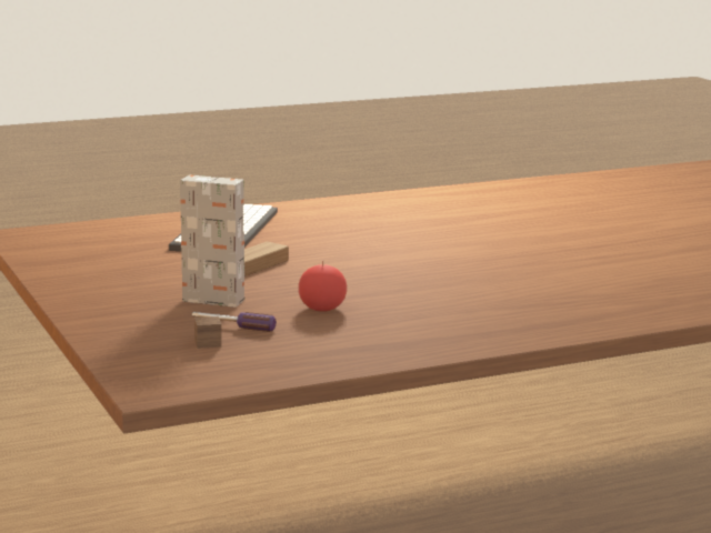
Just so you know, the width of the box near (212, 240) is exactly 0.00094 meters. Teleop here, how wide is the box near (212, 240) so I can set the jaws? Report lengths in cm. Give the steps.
0.00094 meters can't be right, so I'll go by the picture.
Depth ≈ 240.2 cm
Edge pixels: (181, 241), (243, 241)
Size in pixels = 243 - 181 = 62 px
Focal length ≈ 1500 px
Physical size = depth * size in pixels / focal length = 240.2 * 62 / 1500 = 9.9 cm
